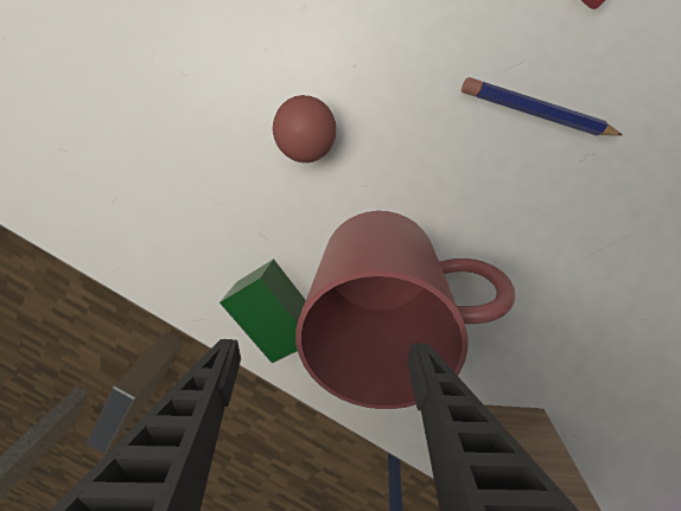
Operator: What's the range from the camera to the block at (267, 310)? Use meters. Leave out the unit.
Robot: 0.262
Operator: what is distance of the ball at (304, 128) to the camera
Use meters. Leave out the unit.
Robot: 0.198
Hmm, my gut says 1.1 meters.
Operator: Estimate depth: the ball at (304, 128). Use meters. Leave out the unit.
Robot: 0.198
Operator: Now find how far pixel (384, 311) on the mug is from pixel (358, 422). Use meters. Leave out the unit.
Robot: 0.148
